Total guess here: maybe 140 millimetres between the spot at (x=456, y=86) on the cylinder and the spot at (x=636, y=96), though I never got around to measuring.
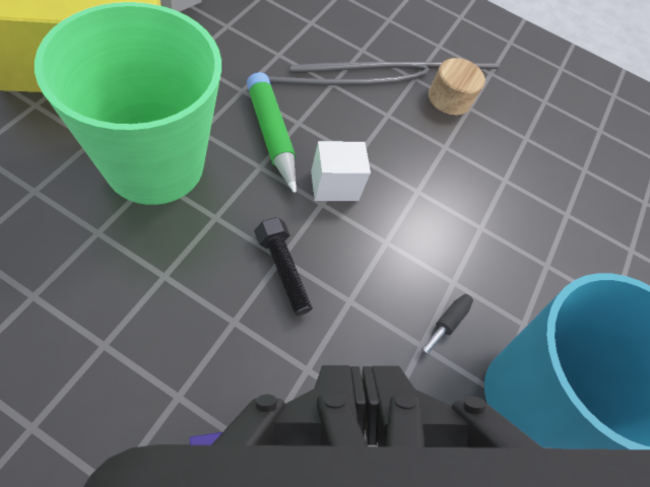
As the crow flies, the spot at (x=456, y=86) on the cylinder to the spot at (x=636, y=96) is 166 millimetres.
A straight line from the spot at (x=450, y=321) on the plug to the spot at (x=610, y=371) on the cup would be 76 millimetres long.
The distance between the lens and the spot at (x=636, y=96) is 384 millimetres.
